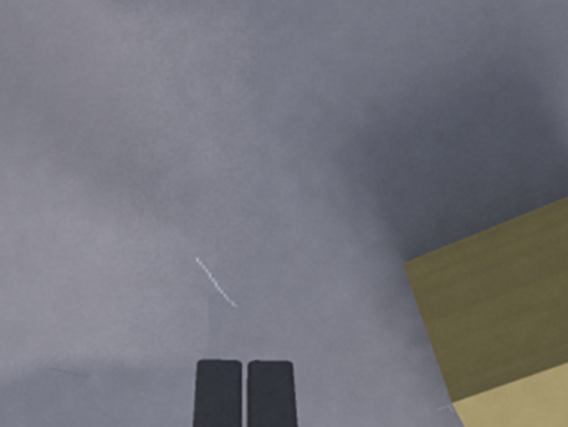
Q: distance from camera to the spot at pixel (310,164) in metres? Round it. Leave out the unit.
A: 0.15
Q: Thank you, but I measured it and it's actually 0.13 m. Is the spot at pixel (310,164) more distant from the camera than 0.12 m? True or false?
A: True.
